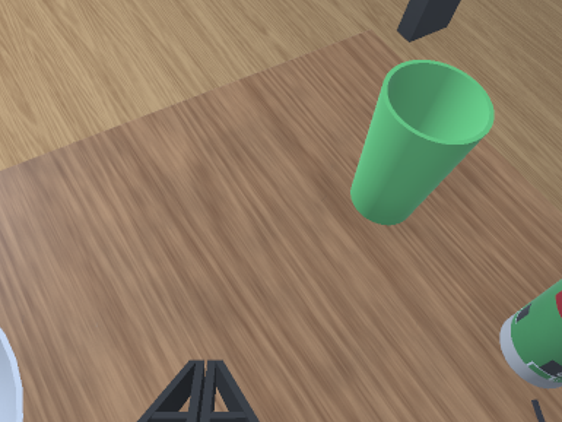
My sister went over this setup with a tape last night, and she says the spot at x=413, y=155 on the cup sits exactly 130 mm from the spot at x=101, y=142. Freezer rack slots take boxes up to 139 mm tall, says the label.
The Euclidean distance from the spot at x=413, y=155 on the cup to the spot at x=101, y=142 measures 130 mm.
